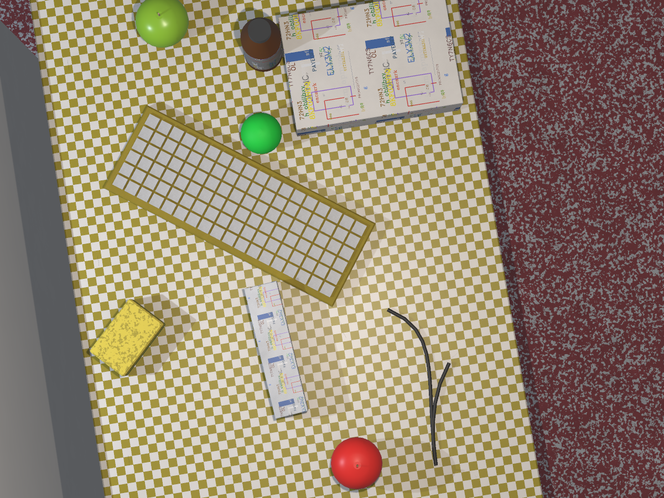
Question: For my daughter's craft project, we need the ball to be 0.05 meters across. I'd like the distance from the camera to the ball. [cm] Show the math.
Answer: True span ≈ 5.5 cm
Opposite edges: (240, 133), (281, 133)
Span in the image = 281 - 240 = 41 px
Focal length ≈ 1360 px
Distance = focal length * true span / span in the image = 1360 * 5.5 / 41 = 182.4 cm
